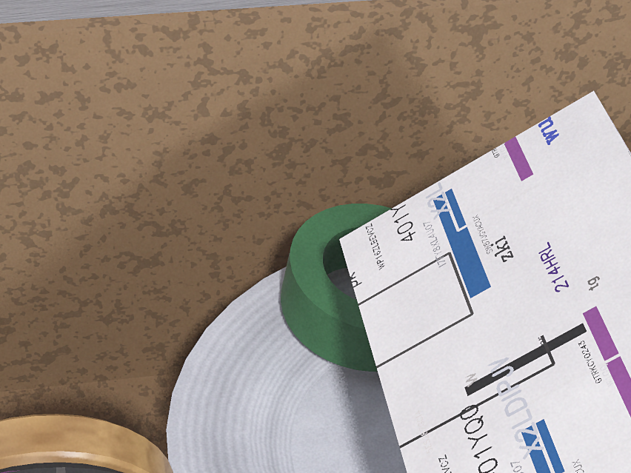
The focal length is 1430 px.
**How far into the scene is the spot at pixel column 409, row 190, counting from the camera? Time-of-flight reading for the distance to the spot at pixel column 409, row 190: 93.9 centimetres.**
93.9 centimetres

